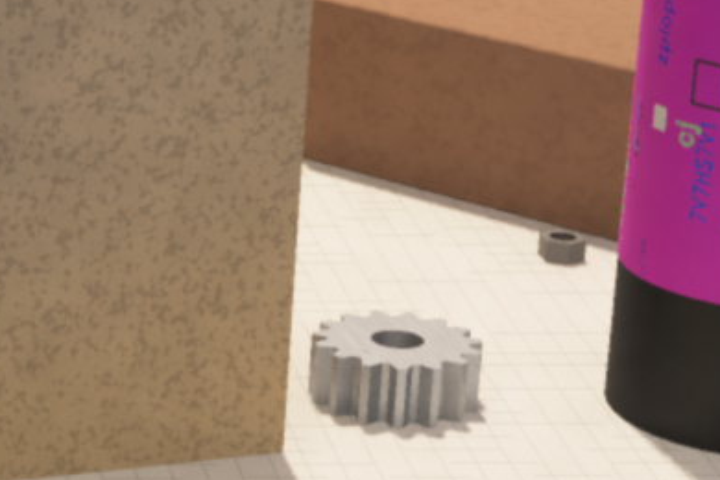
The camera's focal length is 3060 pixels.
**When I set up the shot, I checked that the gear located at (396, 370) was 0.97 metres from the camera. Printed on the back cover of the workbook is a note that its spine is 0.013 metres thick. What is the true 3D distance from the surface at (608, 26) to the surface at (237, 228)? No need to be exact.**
0.34 metres

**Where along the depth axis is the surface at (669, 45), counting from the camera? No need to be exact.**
0.95 metres

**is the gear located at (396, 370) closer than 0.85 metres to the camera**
no

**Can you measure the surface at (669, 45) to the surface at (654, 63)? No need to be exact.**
0.01 metres

